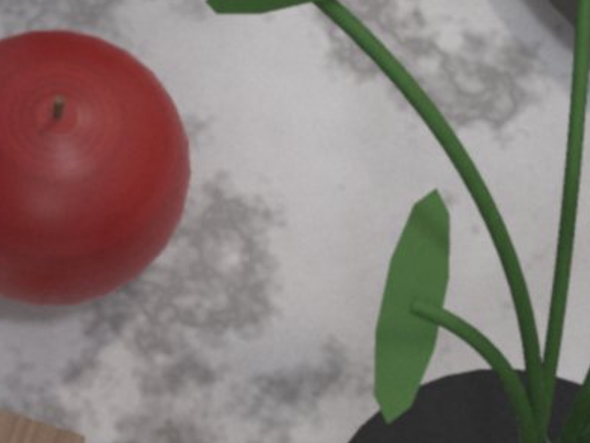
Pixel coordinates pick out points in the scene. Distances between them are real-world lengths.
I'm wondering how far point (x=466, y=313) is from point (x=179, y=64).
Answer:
11 cm
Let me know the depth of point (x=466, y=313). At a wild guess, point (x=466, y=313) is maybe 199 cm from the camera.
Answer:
110 cm
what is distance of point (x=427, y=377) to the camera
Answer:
109 cm
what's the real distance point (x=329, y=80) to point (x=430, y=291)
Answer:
27 cm
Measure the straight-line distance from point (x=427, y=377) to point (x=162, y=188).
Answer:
10 cm
